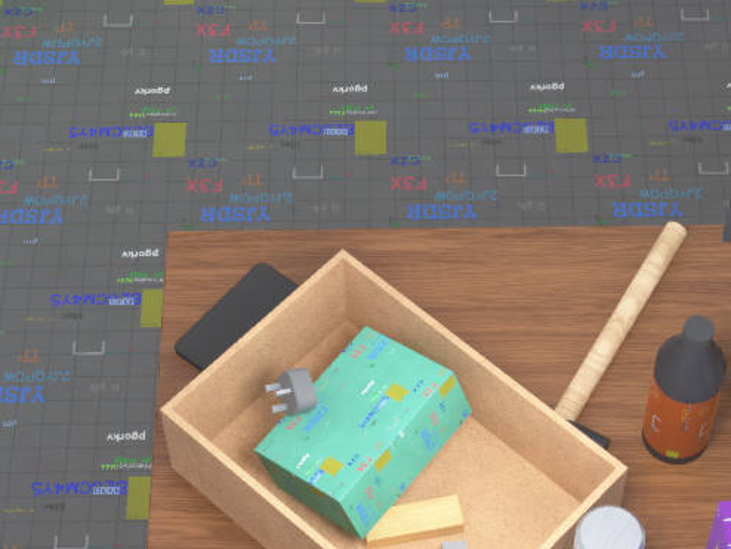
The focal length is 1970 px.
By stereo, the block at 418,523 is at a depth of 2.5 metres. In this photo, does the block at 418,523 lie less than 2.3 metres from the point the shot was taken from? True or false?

false

